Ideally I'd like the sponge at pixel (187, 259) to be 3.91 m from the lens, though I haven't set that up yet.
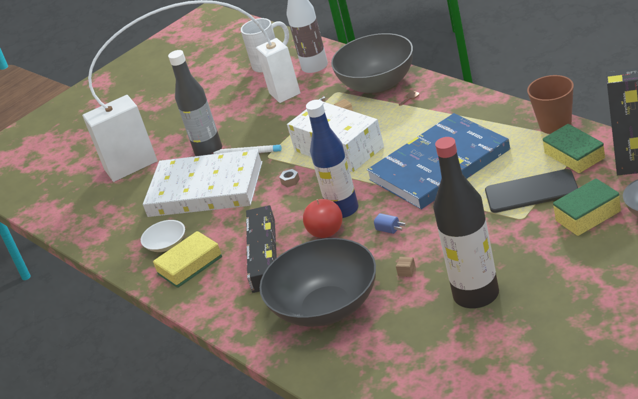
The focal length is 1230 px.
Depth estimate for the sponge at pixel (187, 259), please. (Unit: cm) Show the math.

Actual span ≈ 11.2 cm
Edges: (162, 276), (213, 241)
Span in the image = √((213 − 162)² + (276 − 241)²) = 62 px
Distance = focal length × actual span / span in the image = 1230 × 11.2 / 62 = 222.2 cm
